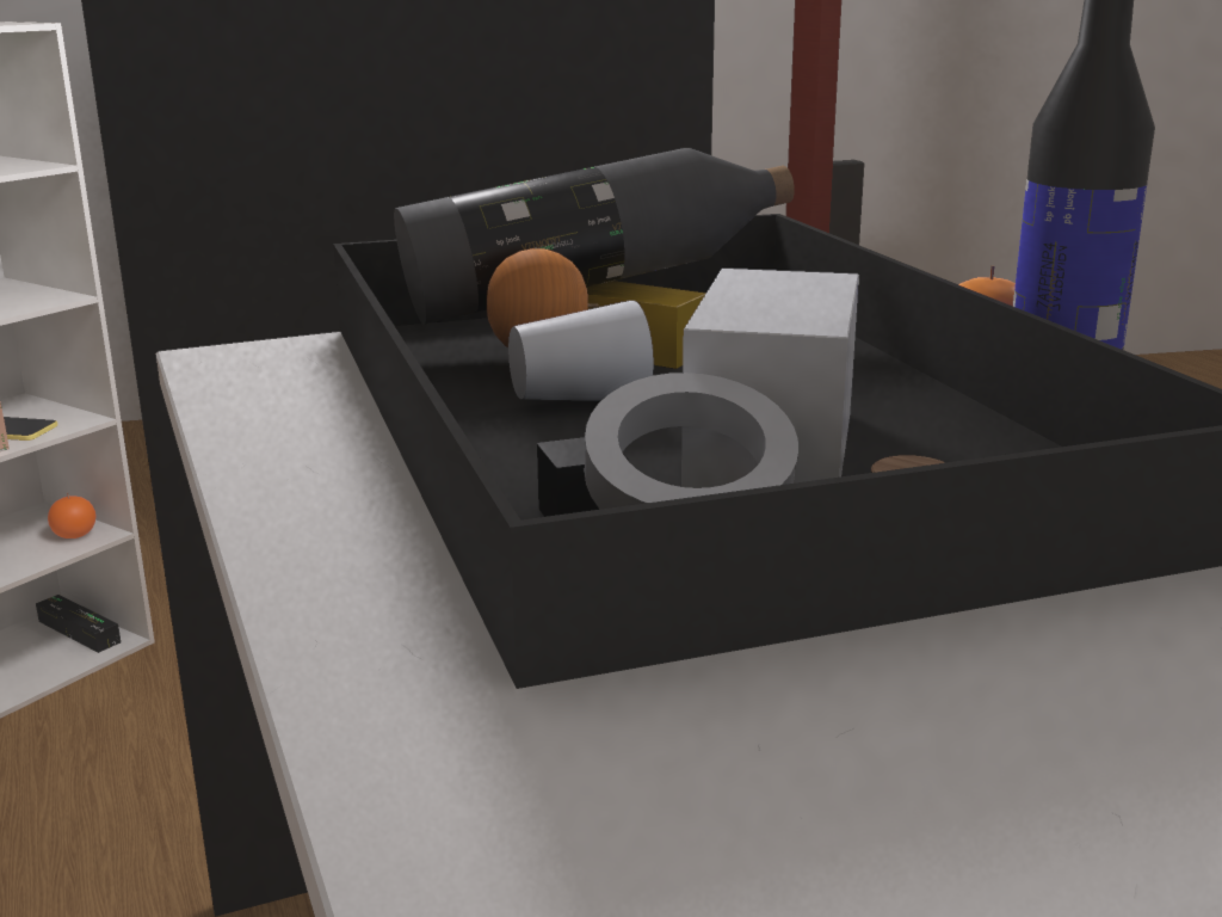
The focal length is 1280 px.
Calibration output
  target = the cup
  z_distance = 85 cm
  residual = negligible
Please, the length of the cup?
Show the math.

Depth = 85.0 cm (your figure)
Endpoints: (511, 373), (650, 343)
Size in pixels = sqrt((650 - 511)^2 + (373 - 343)^2) = 142 px
Physical size = depth * size in pixels / focal length = 85.0 * 142 / 1280 = 9.4 cm
